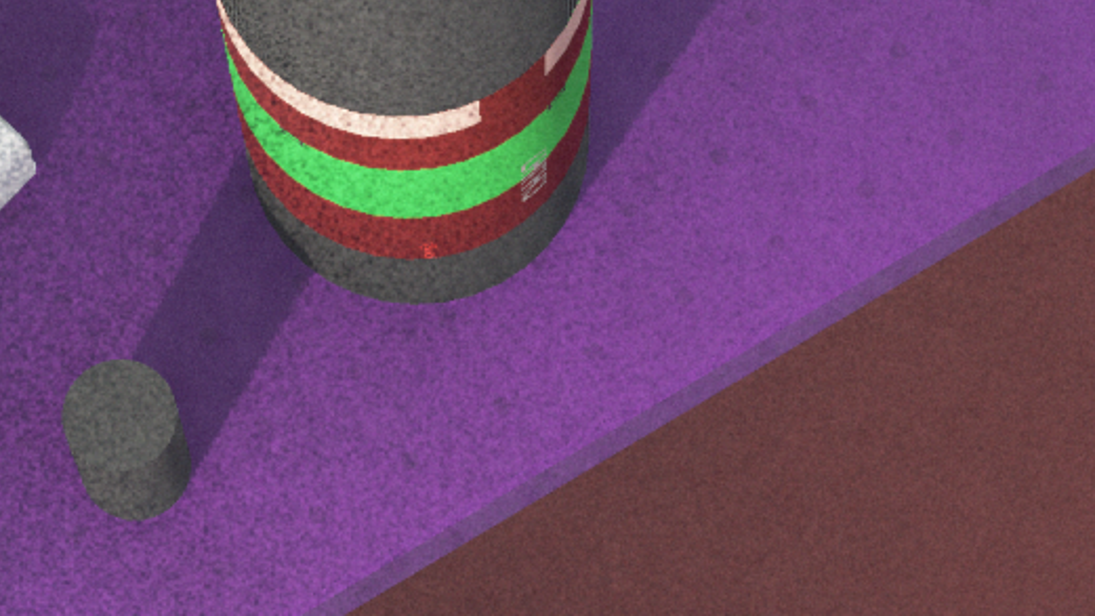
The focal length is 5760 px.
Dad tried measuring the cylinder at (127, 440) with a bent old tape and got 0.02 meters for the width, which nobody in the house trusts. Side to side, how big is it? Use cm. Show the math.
Distance ~ 120.8 cm
Endpoints: (75, 457), (179, 422)
Apparent span = sqrt((179 - 75)**2 + (457 - 422)**2) = 110 px
True span = distance * apparent span / focal length = 120.8 * 110 / 5760 = 2.3 cm
